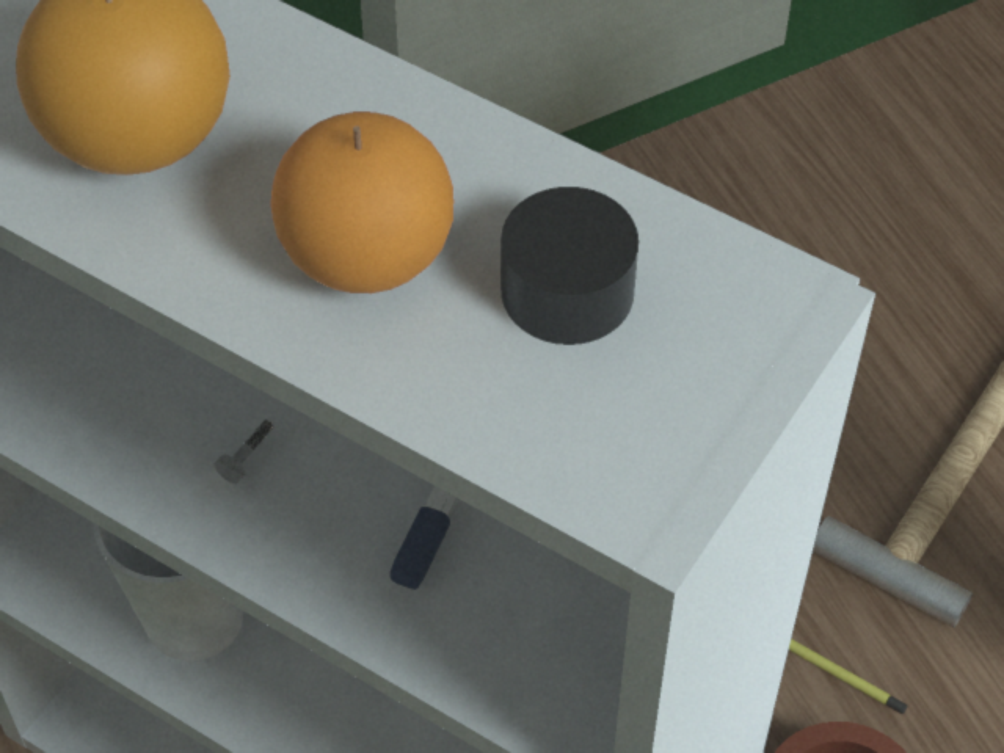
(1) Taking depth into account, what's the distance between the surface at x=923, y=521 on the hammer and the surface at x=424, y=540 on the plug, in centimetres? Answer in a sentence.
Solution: The direct distance between the surface at x=923, y=521 on the hammer and the surface at x=424, y=540 on the plug works out to 59.2 centimeters.
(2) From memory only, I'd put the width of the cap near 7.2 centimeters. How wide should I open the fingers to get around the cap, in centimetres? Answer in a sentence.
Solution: Width-wise, the cap comes in at 4.9 centimeters.
